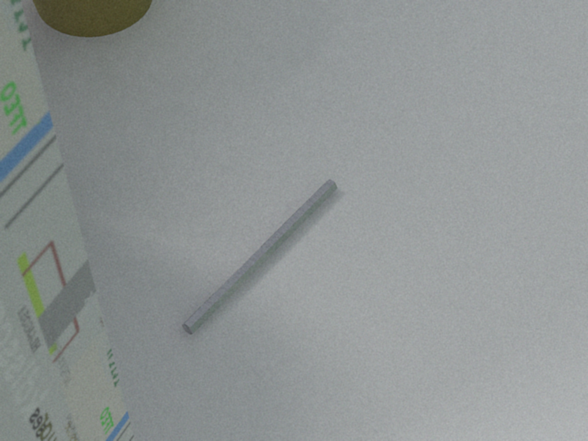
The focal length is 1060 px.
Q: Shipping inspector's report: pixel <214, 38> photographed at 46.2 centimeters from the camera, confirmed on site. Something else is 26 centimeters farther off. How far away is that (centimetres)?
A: It works out to 72.2 centimeters.
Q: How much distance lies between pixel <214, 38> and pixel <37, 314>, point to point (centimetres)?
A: Measured in 3D, the distance from pixel <214, 38> to pixel <37, 314> is 27.1 centimeters.
